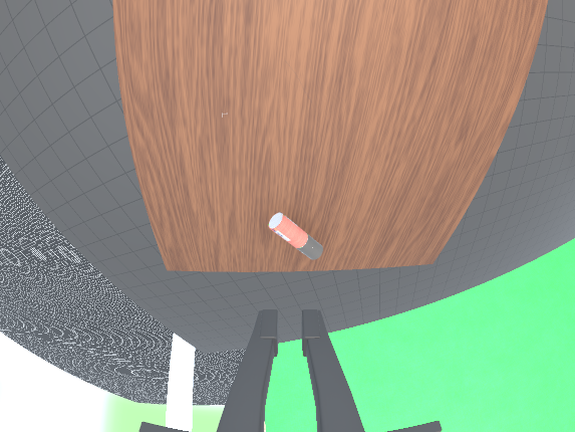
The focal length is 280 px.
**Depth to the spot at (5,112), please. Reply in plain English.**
It's roughly 114 mm from the lens.

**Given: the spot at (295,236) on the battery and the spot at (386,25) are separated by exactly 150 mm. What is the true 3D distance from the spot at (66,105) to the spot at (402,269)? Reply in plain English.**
It comes to 321 mm.

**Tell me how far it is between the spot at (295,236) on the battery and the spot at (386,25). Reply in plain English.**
That's given as 150 mm.

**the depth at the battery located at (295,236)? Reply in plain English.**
199 mm.

